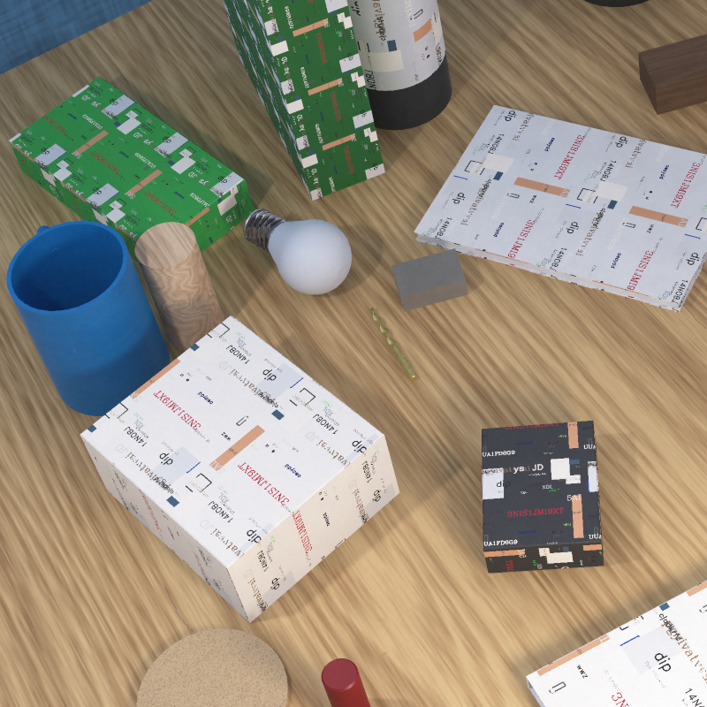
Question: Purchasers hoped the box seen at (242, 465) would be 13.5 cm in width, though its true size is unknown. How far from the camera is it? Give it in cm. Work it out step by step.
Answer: True size ≈ 13.9 cm
Edges: (156, 536), (325, 389)
Size in pixels = √((325 − 156)² + (536 − 389)²) = 224 px
Focal length ≈ 1770 px
Depth = focal length × true size ÷ size in pixels = 1770 × 13.9 ÷ 224 = 109.8 cm
